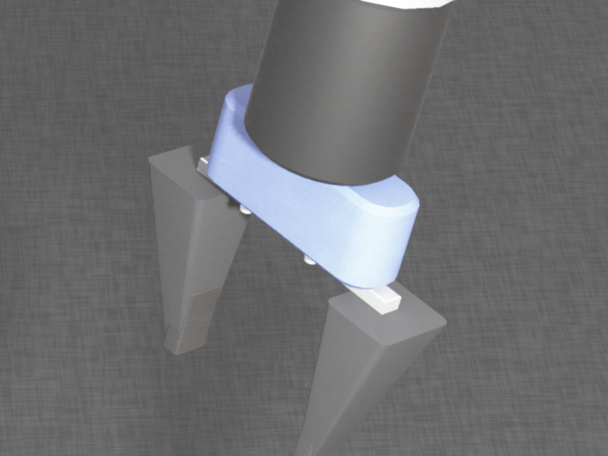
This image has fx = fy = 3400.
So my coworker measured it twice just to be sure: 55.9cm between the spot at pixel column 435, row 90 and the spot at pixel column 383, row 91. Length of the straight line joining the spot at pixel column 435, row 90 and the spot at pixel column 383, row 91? 55.9cm
